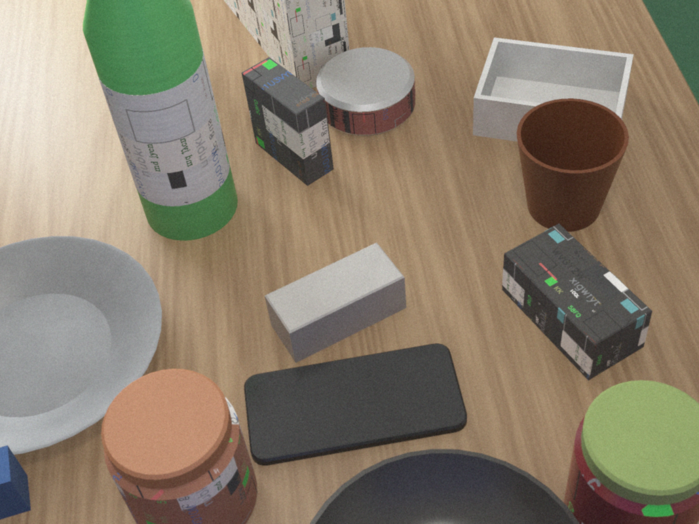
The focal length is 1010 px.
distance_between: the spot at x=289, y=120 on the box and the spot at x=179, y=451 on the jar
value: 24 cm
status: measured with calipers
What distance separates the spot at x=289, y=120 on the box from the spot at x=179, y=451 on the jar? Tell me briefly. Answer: 24 cm, as you mentioned.
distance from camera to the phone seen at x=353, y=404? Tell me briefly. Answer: 51.9 cm.
